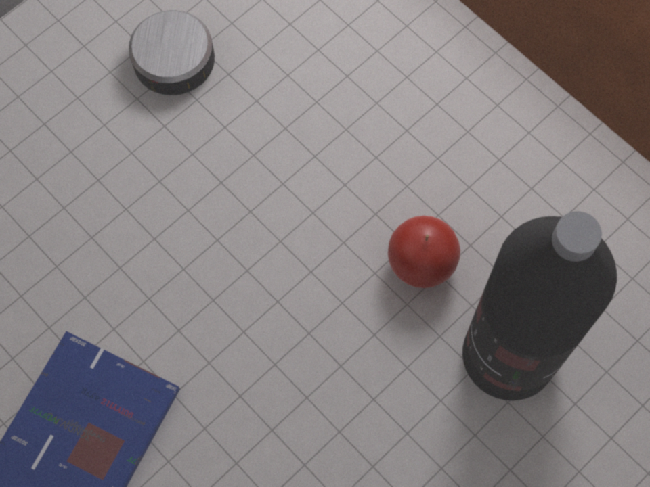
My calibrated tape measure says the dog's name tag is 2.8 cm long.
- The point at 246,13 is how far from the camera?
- Looks like 113.6 cm.
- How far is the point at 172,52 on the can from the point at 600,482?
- Approximately 58.5 cm.
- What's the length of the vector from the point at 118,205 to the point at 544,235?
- 47.7 cm
